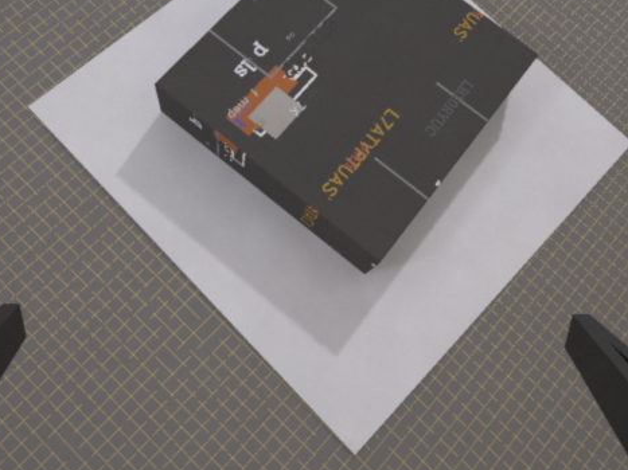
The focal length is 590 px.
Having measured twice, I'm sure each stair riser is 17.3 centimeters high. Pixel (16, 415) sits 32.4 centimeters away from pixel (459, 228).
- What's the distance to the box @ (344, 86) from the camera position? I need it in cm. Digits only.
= 40.6
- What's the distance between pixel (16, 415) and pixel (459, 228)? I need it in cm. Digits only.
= 32.4
